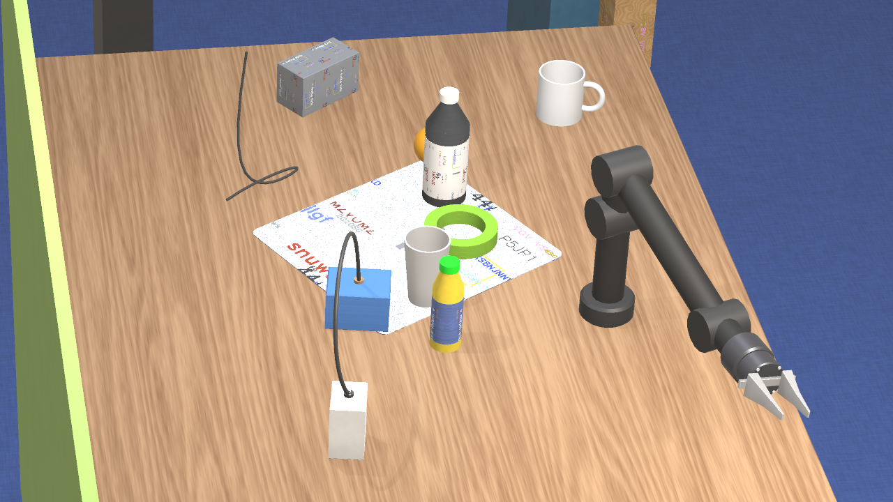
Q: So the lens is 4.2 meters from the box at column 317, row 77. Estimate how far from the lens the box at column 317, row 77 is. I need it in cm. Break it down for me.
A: Distance from the camera: about 420.0 cm (given)
So the depth is 420.0 cm.
